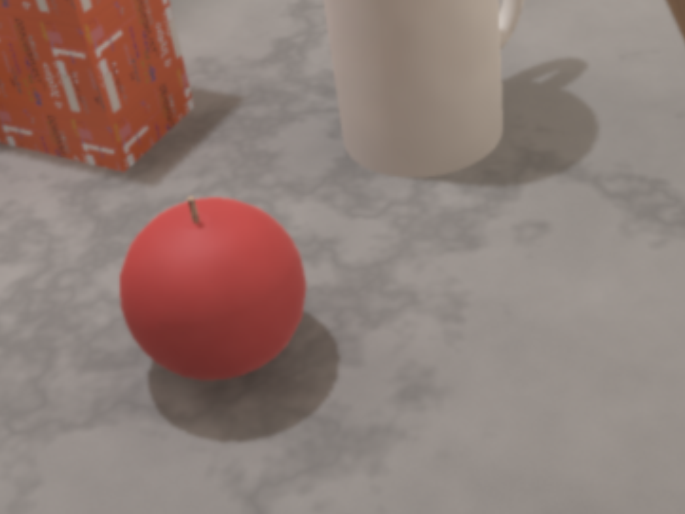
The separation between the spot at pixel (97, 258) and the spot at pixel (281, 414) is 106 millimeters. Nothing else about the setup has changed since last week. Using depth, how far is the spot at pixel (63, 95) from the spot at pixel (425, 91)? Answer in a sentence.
I get 138 millimeters.
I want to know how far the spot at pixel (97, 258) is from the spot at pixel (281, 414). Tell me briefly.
From what you told me, 106 millimeters.
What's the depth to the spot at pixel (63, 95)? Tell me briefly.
Depth: 422 millimeters.
